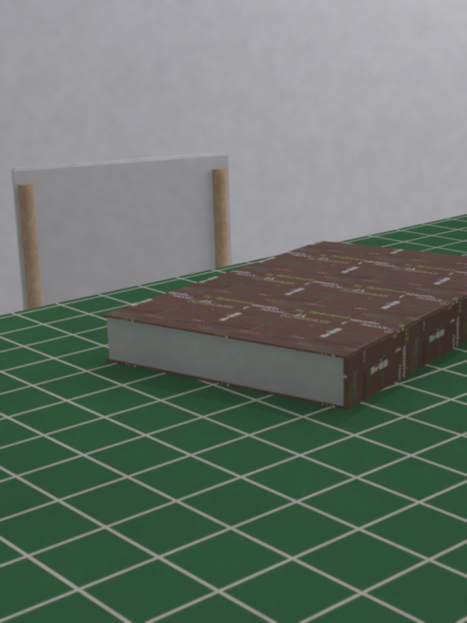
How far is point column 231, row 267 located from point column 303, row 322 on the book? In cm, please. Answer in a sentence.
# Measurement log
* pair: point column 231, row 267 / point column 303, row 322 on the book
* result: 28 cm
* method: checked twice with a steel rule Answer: You said it's 28 centimeters.
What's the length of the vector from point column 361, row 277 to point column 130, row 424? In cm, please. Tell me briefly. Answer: 23.1 centimeters
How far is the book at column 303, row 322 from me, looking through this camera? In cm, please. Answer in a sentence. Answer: That's 64.7 centimeters.
